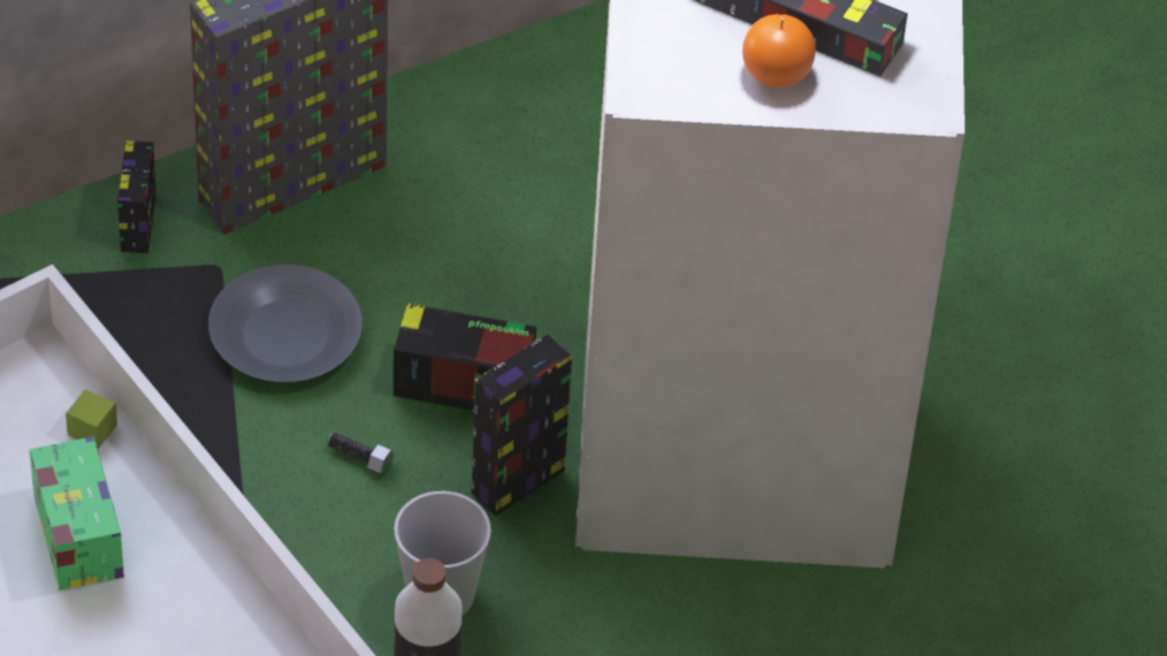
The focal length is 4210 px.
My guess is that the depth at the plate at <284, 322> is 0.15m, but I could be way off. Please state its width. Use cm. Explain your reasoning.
Depth ≈ 425.4 cm
Opposite edges: (208, 323), (361, 323)
Apparent size = 361 − 208 = 153 px
True size = depth × apparent size / focal length = 425.4 × 153 / 4210 = 15.5 cm
